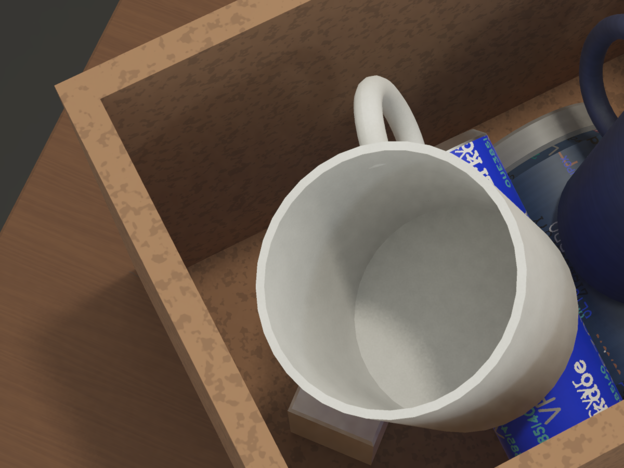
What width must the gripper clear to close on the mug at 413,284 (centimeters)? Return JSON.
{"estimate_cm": 9.1}
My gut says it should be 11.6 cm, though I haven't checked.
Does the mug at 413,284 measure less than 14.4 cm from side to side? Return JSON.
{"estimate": true}
